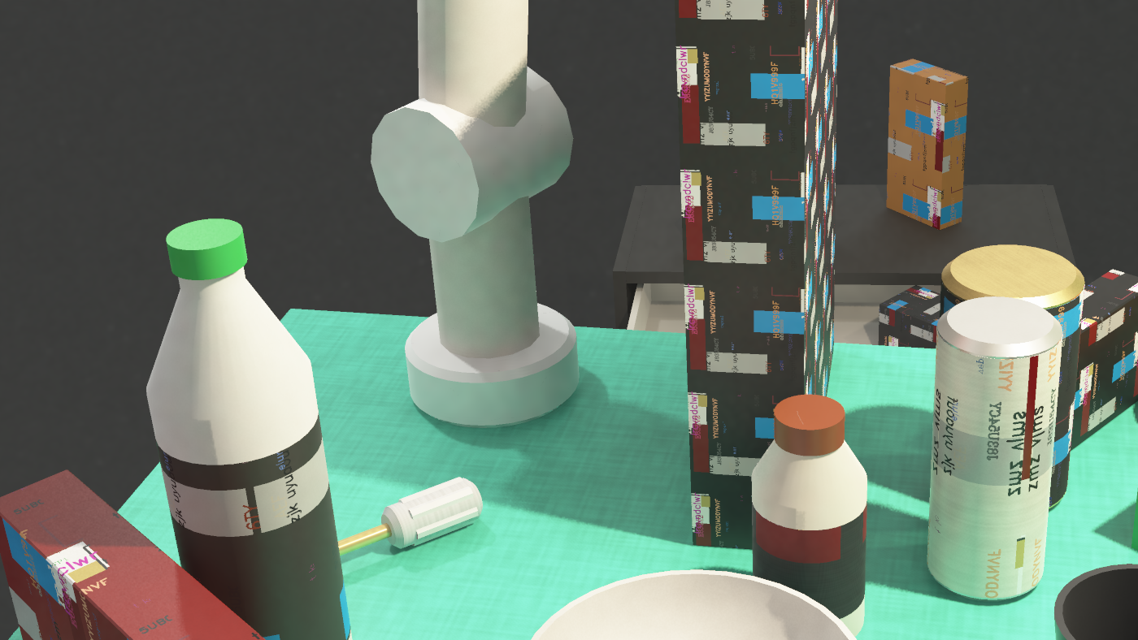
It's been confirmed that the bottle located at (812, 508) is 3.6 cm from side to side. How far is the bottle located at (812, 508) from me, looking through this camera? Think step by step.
Physical size ≈ 3.6 cm (your figure)
Opposite edges: (752, 515), (866, 515)
Size in pixels = 866 − 752 = 114 px
Focal length ≈ 1700 px
Depth = focal length × physical size / size in pixels = 1700 × 3.6 / 114 = 53.7 cm
